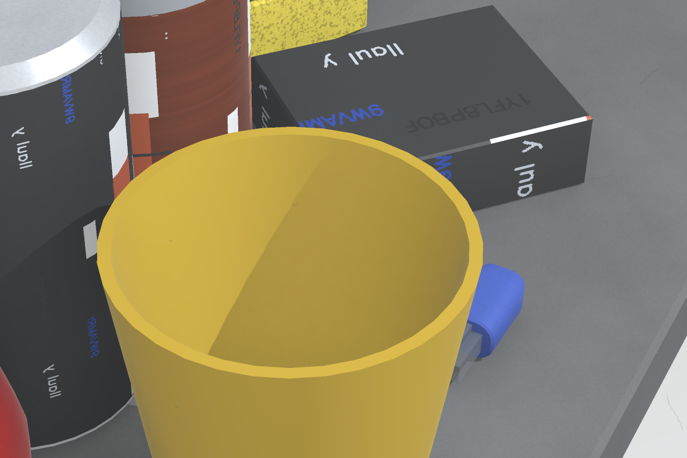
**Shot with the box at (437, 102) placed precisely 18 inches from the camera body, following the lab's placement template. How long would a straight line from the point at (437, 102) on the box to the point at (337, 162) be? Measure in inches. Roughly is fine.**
4

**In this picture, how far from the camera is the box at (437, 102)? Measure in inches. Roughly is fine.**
18

